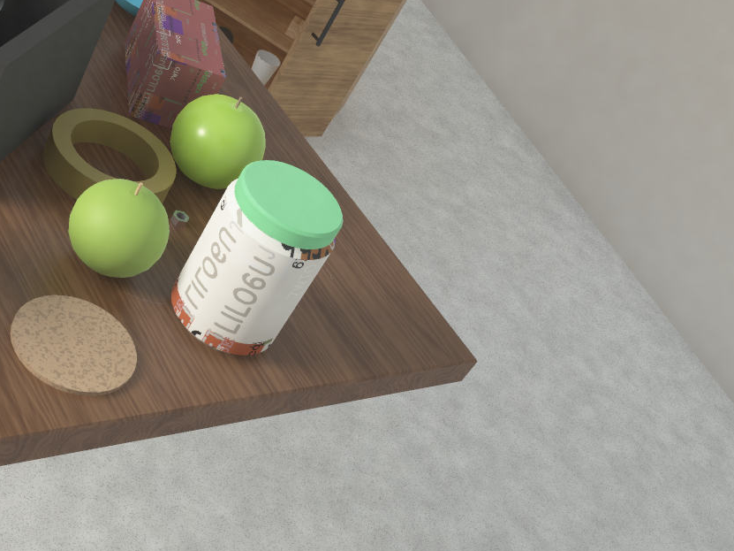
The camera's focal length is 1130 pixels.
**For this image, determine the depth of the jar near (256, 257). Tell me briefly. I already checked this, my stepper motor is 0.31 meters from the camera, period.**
I'd say 0.771 meters.

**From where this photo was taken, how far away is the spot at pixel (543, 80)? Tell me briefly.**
3.619 meters.

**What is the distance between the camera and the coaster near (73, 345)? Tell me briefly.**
The depth is 0.751 meters.

